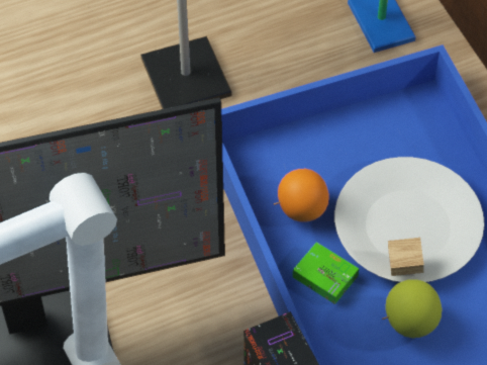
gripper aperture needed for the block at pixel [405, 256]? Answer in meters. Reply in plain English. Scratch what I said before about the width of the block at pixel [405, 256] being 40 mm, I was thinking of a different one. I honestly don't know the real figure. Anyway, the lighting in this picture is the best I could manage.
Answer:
The span of the block at pixel [405, 256] from edge to edge is 0.05 m.
